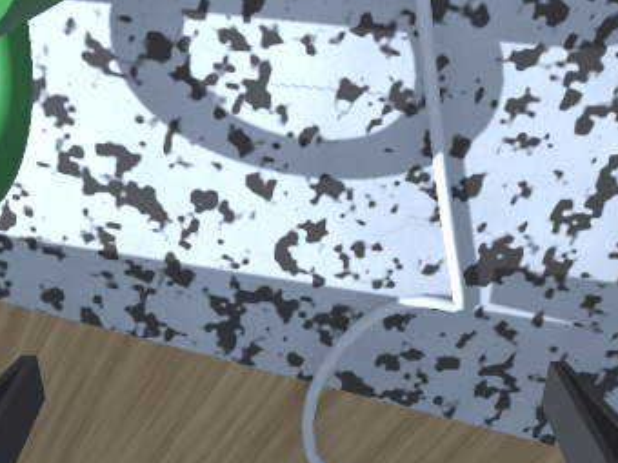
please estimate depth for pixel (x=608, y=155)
About 18.1 centimetres from the camera.

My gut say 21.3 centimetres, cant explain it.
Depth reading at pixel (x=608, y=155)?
Approximately 18.1 centimetres.

